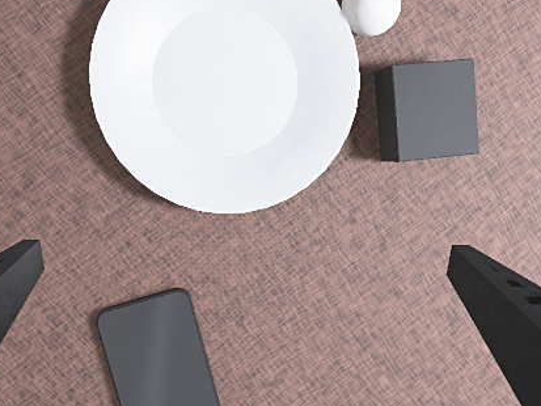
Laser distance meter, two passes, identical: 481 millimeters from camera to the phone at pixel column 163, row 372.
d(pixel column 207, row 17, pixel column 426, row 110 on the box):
221 millimeters
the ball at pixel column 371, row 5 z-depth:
445 millimeters
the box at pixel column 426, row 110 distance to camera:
473 millimeters
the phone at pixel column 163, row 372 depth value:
481 millimeters
